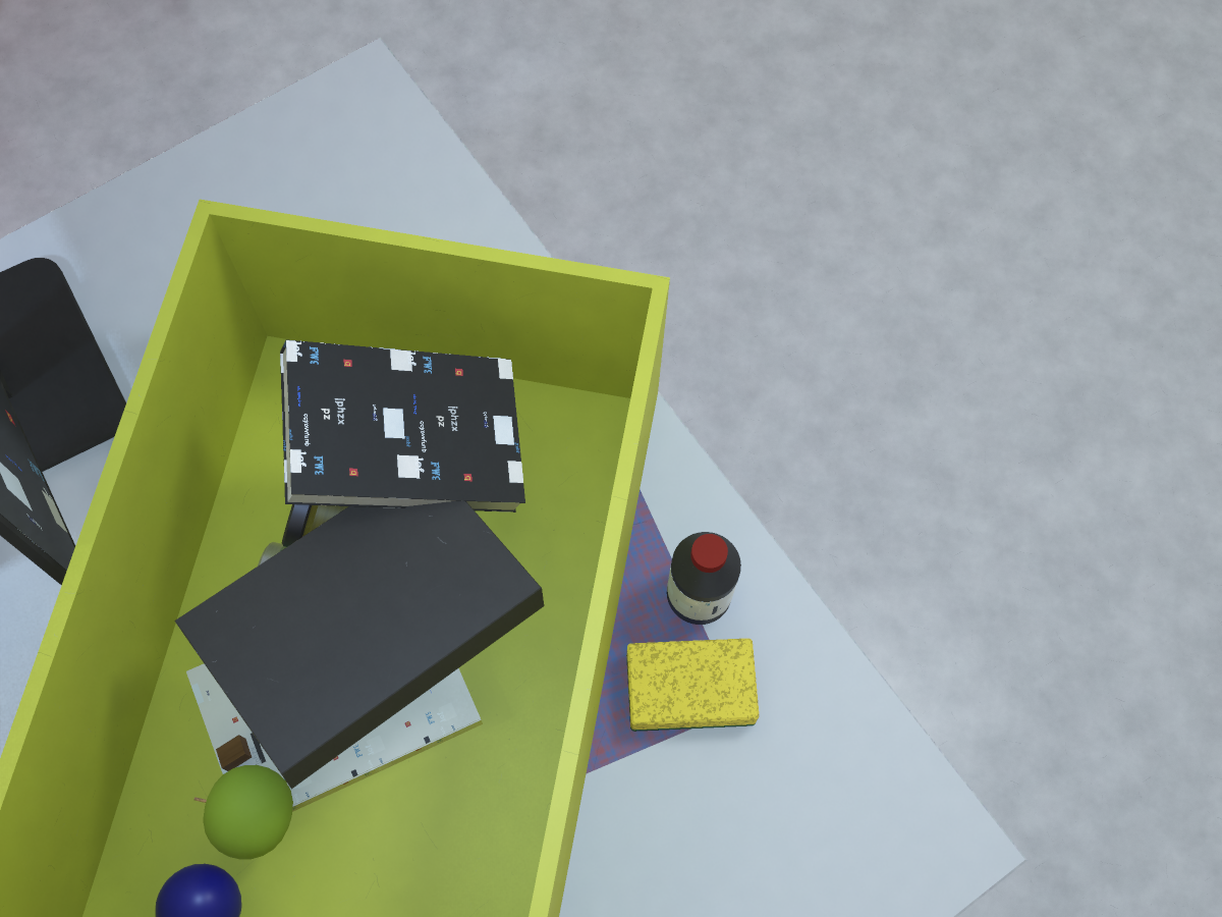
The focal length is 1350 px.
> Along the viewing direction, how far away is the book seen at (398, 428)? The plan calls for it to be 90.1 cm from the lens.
108 cm
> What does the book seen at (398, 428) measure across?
13.3 cm
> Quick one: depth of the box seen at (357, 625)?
102.6 cm
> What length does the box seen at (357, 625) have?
23.3 cm
